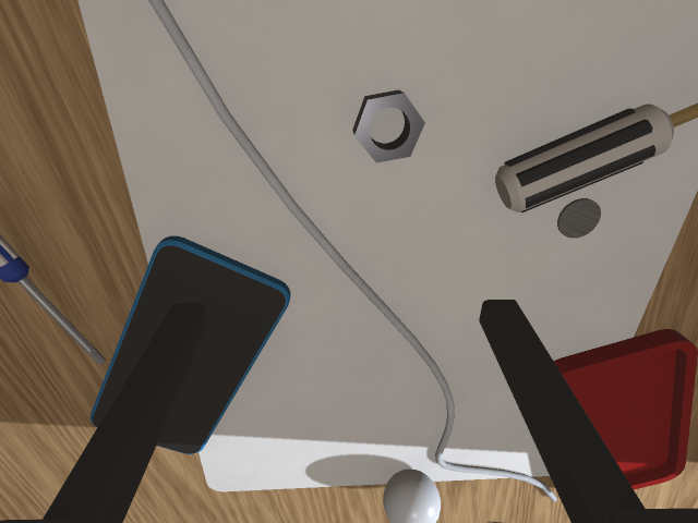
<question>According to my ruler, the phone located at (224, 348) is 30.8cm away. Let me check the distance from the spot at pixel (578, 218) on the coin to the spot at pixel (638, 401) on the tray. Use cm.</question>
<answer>21.6cm</answer>
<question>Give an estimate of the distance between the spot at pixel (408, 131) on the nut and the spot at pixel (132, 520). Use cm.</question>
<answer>48.4cm</answer>
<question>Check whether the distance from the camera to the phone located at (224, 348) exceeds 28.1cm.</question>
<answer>yes</answer>
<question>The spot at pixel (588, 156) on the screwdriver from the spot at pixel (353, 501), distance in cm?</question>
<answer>40.3cm</answer>
